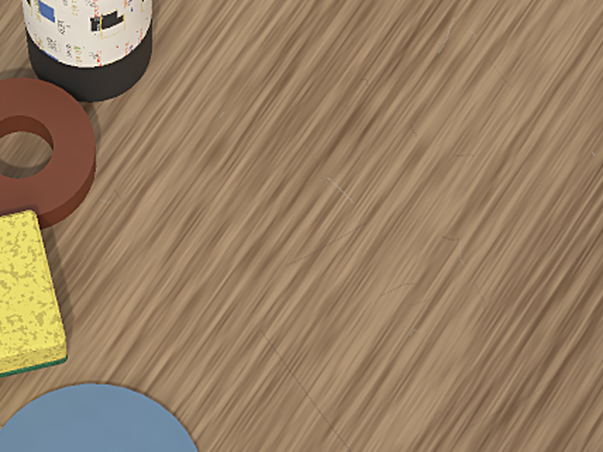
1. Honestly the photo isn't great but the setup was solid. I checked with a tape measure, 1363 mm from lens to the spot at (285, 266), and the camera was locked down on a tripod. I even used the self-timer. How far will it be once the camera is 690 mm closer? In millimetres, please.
673 mm.
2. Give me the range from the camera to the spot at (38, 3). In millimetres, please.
1296 mm.
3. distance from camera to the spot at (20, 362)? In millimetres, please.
1314 mm.
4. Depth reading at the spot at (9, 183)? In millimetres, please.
1348 mm.
